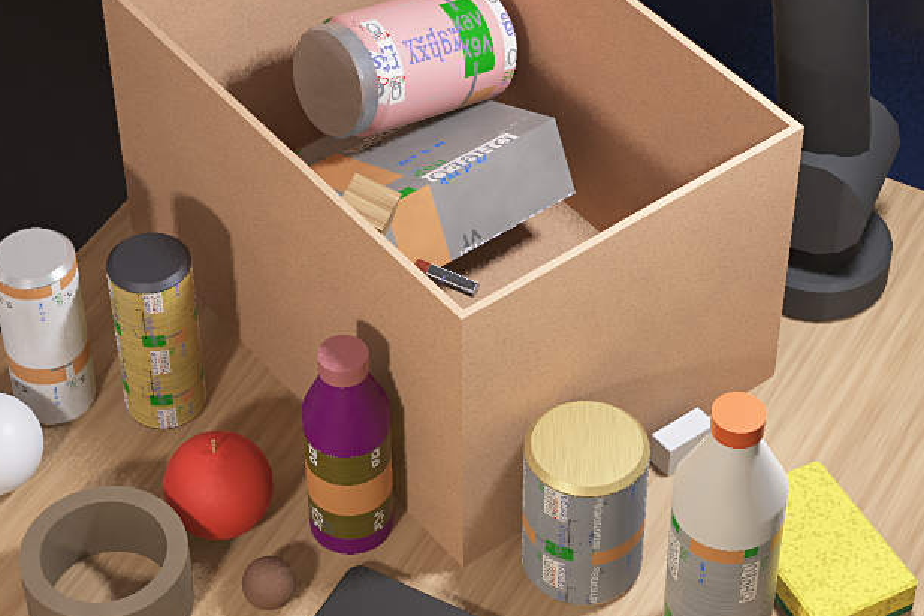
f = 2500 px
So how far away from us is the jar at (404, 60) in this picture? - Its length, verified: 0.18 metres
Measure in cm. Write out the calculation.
Actual size = 18.0 cm, as given
Edge pixels: (296, 91), (513, 29)
Size in the image = √((513 - 296)² + (91 - 29)²) = 226 px
Distance = focal length × actual size / size in the image = 2500 × 18.0 / 226 = 199.1 cm
